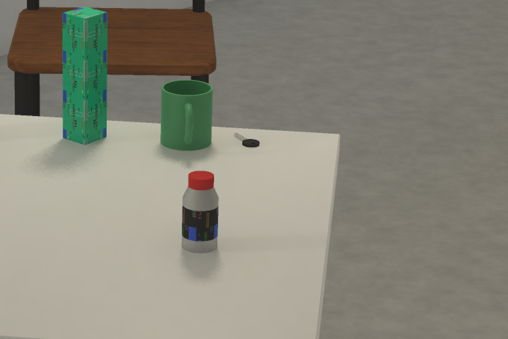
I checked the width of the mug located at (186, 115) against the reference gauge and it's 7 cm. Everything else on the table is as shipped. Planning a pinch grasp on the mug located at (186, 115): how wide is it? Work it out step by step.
True size ≈ 7.0 cm (from the question)
Answer: 7.0 cm
